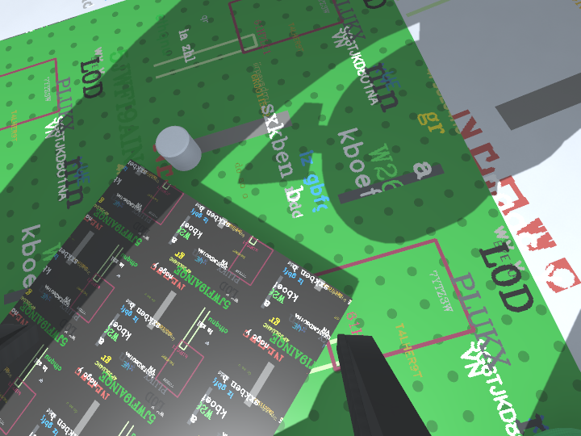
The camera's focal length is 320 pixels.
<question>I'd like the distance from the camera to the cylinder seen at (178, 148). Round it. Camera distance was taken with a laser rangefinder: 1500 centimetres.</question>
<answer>1500 centimetres can't be right. It looks like about 19 centimetres.</answer>
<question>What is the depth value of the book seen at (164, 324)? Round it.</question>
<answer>17 centimetres</answer>
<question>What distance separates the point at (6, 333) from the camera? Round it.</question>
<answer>8 centimetres</answer>
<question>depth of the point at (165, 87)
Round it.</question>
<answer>23 centimetres</answer>
